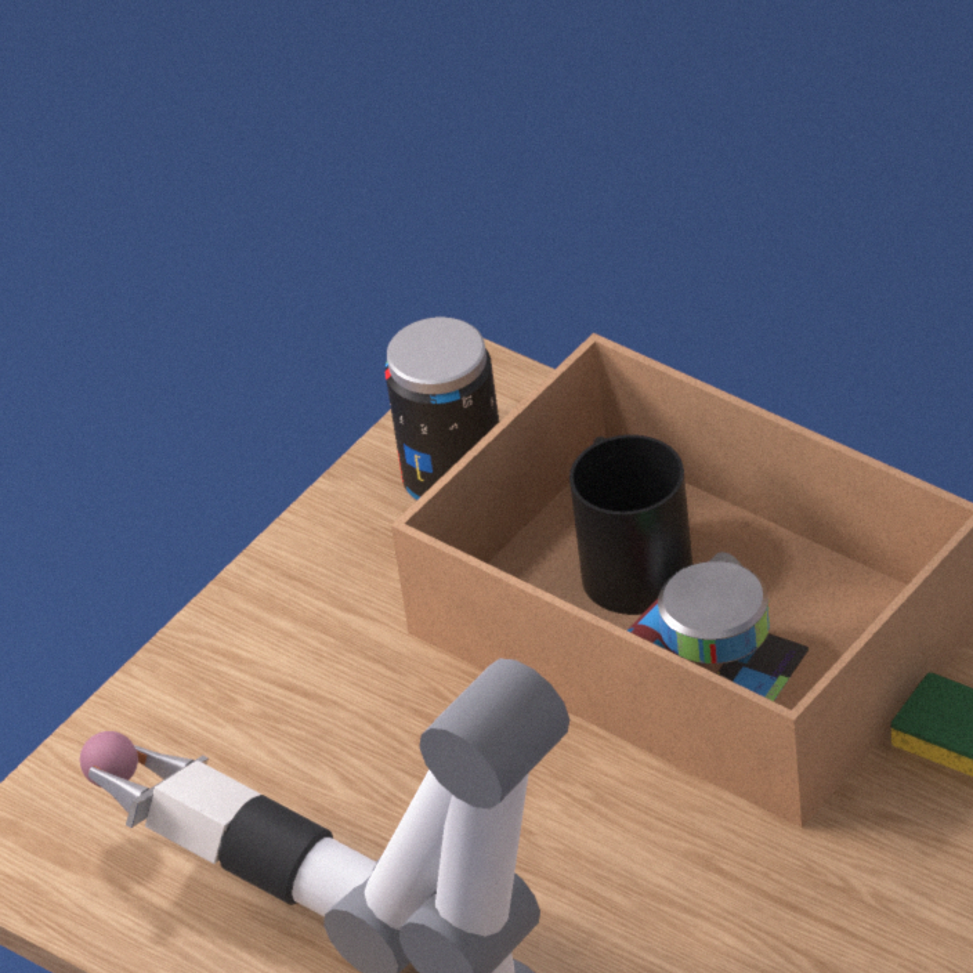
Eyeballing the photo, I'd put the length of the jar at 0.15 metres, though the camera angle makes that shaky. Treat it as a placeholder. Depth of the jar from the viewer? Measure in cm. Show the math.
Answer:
True size ~ 11.9 cm
Edges: (430, 318), (453, 465)
Size in the image = sqrt((453 - 430)**2 + (465 - 318)**2) = 149 px
Focal length ~ 4350 px
Distance from the camera = focal length * true size / size in the image = 4350 * 11.9 / 149 = 347.4 cm
